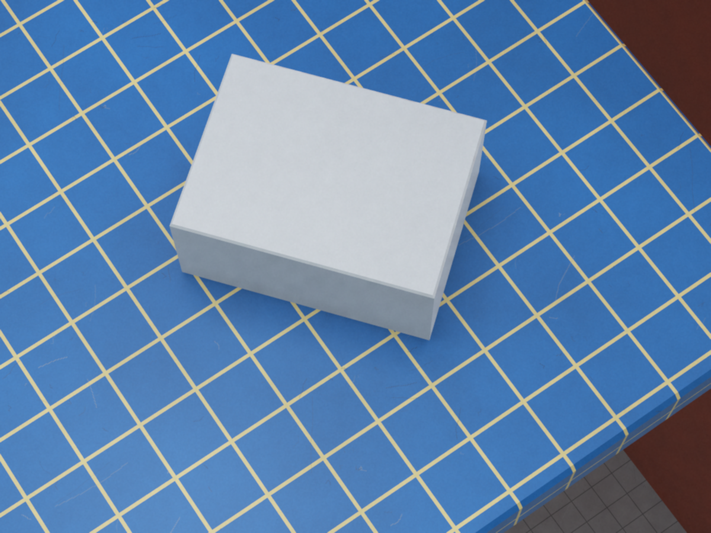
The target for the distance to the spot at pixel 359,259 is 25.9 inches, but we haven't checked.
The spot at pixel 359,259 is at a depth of 22.5 inches.
